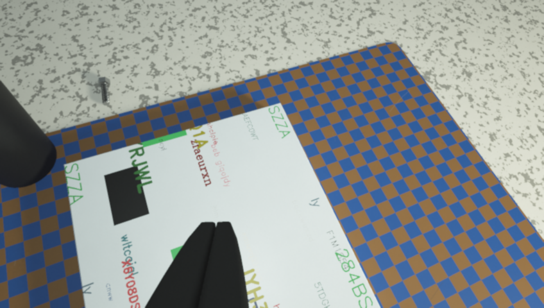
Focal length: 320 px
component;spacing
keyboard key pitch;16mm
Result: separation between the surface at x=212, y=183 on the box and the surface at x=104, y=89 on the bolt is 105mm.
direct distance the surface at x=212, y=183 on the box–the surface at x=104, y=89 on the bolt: 105mm
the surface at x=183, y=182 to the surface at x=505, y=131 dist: 232mm
